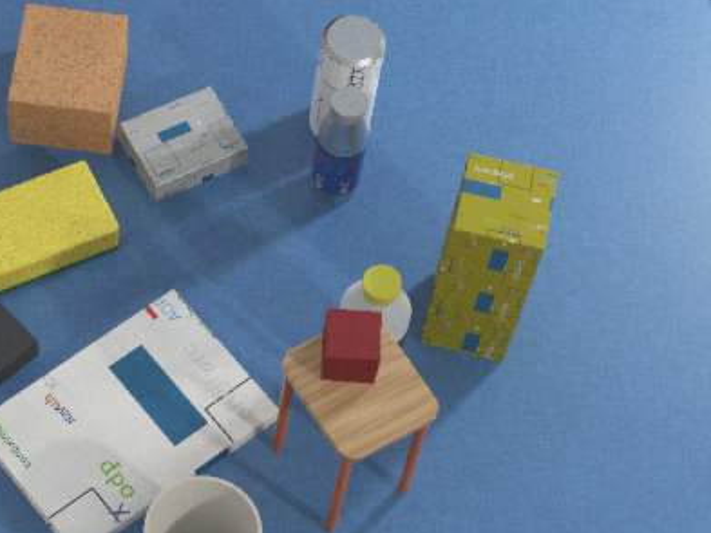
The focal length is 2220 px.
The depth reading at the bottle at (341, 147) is 184 cm.
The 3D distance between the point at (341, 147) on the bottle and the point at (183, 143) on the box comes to 15 cm.
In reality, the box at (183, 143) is 9 cm wide.
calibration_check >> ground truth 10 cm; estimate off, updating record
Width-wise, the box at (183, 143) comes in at 10 cm.
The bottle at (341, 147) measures 4 cm across.
